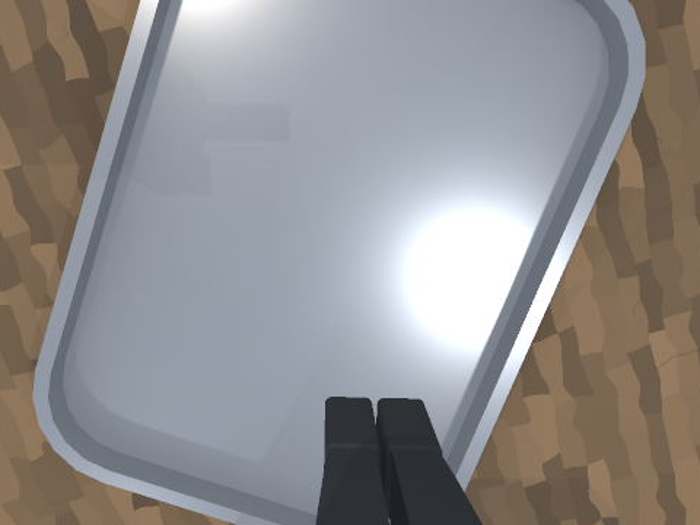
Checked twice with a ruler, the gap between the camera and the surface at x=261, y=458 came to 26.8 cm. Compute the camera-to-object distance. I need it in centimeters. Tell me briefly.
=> The stated value is 26.8 cm.
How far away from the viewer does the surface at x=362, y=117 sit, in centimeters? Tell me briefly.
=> The depth is 24.2 cm.
